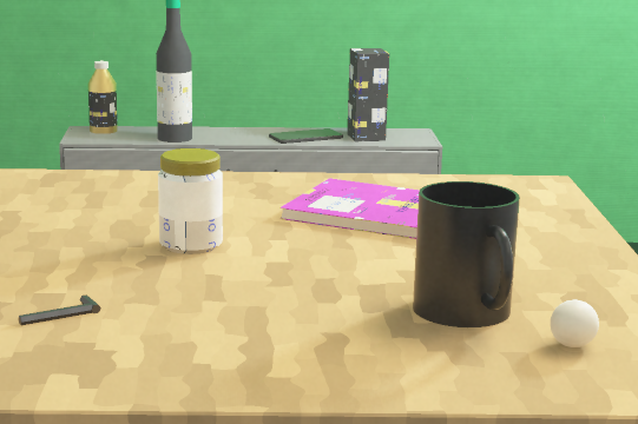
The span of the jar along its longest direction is 10.6 centimetres.
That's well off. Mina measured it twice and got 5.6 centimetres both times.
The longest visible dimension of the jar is 5.6 centimetres.
